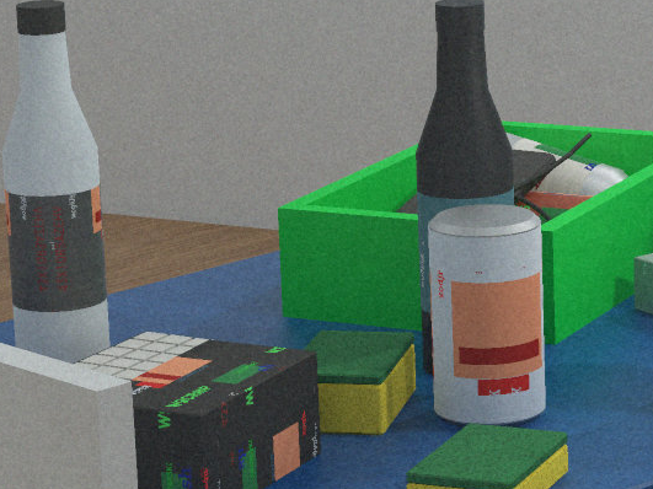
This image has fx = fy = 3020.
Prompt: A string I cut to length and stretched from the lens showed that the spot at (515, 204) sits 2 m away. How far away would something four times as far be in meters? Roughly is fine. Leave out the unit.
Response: 8

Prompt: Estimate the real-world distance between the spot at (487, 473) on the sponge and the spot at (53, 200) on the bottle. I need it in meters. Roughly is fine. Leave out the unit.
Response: 0.4

